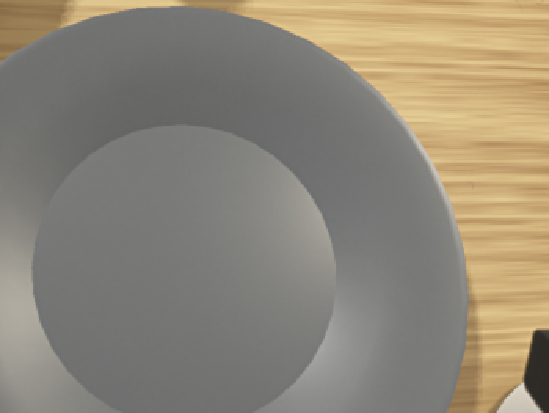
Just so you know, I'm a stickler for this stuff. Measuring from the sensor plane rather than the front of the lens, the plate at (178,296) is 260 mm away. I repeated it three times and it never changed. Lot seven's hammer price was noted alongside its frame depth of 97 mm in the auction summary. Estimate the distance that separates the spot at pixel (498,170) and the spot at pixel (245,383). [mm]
I get 171 mm.
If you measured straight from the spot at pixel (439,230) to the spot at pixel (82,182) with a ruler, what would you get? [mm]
Straight line: 161 mm.
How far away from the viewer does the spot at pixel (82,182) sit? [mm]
The camera is 264 mm from the spot at pixel (82,182).
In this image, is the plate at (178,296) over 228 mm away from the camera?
Yes
